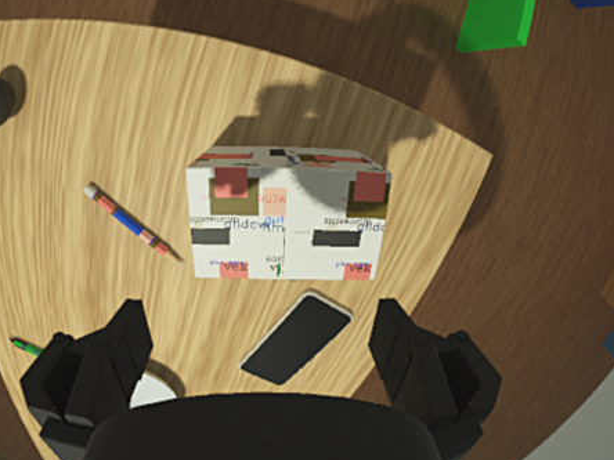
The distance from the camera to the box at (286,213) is 0.204 metres.
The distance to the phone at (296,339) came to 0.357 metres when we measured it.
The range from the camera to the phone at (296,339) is 0.357 metres.
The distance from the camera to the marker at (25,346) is 0.324 metres.
